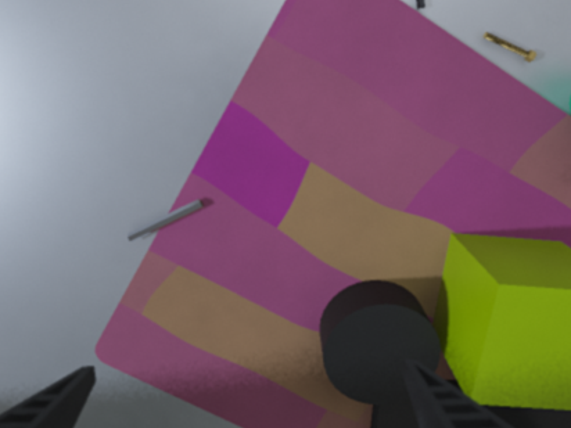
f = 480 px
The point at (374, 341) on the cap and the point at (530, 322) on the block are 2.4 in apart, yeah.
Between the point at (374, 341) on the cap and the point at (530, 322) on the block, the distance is 2.4 in.
